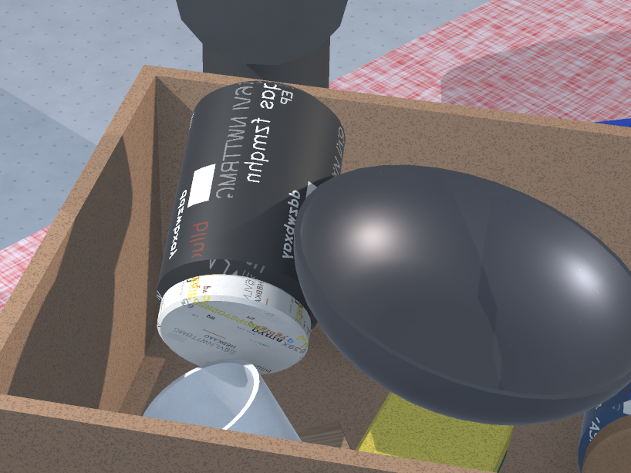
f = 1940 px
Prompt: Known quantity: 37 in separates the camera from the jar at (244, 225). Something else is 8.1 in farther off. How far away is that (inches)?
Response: 45.1

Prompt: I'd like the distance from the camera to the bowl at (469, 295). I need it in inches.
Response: 39.3

